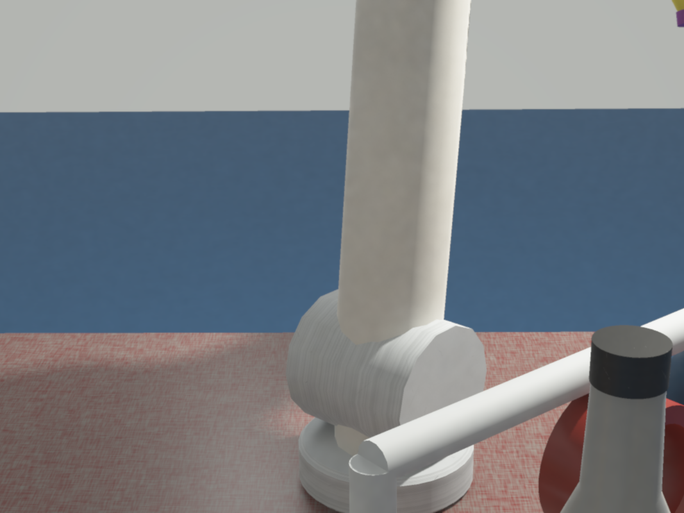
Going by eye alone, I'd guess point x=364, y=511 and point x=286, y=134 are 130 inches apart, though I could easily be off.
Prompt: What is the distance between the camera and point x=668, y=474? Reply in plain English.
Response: About 29.2 inches from the camera.

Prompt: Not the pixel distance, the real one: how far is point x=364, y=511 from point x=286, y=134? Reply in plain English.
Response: Looks like 160.2 inches.

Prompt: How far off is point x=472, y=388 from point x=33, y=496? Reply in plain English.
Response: It comes to 13.7 inches.

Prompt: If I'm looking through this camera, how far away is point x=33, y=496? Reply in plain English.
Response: 36.1 inches, roughly.

